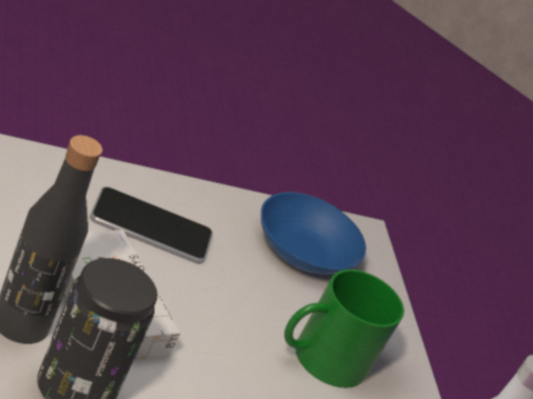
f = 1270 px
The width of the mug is 9.7 cm.
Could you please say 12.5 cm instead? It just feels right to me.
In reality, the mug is 9.7 cm wide.
